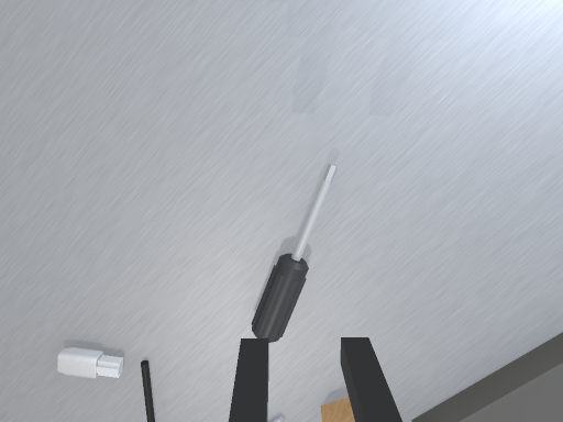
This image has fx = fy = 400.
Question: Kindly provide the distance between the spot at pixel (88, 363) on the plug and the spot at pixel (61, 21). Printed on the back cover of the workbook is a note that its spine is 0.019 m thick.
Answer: 0.217 m.

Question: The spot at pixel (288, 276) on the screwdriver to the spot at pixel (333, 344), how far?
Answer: 0.071 m.

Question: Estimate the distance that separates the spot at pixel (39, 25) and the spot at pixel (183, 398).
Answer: 0.261 m.

